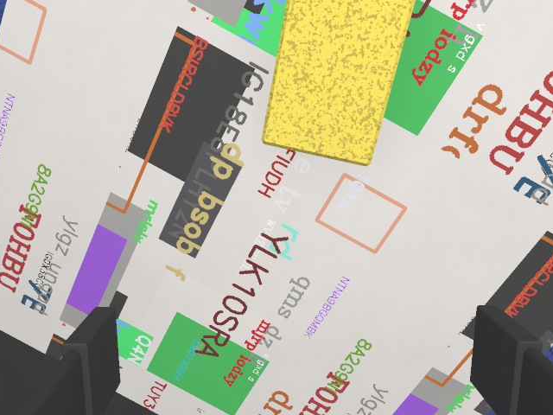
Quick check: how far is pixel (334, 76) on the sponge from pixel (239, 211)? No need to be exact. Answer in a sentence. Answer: The distance from pixel (334, 76) on the sponge to pixel (239, 211) is 11cm.
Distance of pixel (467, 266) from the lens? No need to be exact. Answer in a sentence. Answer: The depth at pixel (467, 266) is 29cm.
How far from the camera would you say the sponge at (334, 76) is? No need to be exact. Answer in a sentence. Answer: The camera is separated from the sponge at (334, 76) by 23cm.
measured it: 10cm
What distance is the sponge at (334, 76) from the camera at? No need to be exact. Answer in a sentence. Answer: The camera sees the sponge at (334, 76) at a depth of 10cm.
